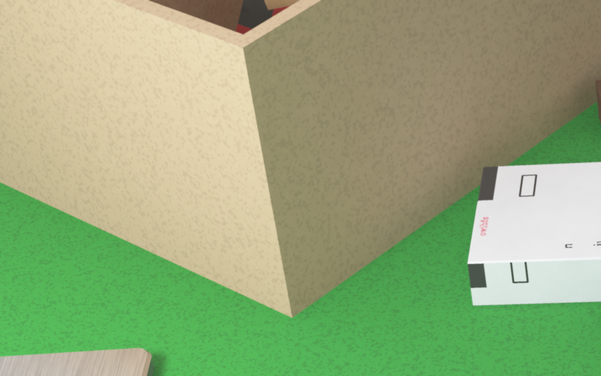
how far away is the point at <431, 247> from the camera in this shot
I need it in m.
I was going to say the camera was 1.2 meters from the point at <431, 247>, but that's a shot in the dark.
1.3
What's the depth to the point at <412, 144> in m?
1.3
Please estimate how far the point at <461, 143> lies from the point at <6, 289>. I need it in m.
0.3
